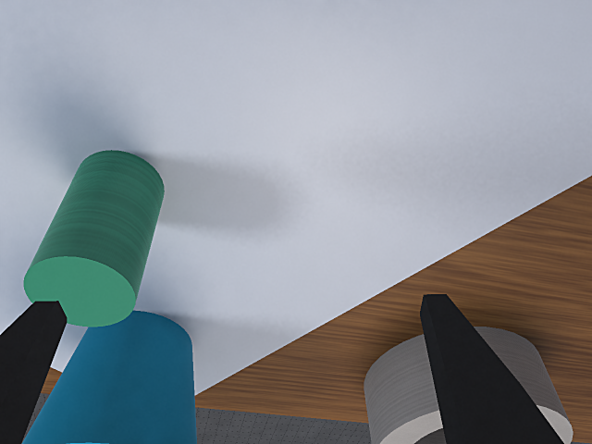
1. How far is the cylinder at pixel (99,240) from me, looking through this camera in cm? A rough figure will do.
The distance from the camera to the cylinder at pixel (99,240) is 18 centimetres.
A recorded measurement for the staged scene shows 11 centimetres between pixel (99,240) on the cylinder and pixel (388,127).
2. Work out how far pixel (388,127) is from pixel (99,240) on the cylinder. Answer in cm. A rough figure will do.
Pixel (99,240) on the cylinder and pixel (388,127) are 11 centimetres apart.
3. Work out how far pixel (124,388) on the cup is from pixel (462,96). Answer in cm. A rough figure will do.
The direct distance between pixel (124,388) on the cup and pixel (462,96) works out to 18 centimetres.
